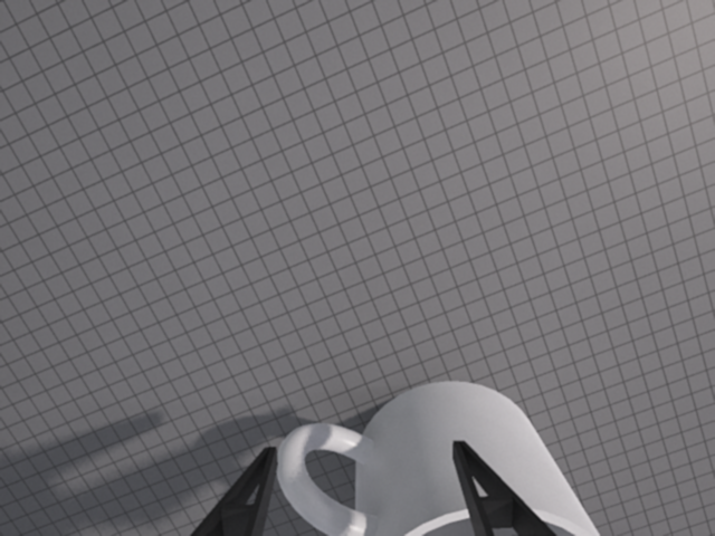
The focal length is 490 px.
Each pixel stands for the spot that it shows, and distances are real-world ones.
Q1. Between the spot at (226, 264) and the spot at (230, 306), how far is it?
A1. 1.8 centimetres.

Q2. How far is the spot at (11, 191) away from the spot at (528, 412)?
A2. 23.5 centimetres.

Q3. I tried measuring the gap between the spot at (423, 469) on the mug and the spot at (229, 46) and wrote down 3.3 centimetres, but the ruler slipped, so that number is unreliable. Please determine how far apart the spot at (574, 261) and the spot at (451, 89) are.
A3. 8.6 centimetres.

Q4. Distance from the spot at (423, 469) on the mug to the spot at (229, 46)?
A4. 16.6 centimetres.

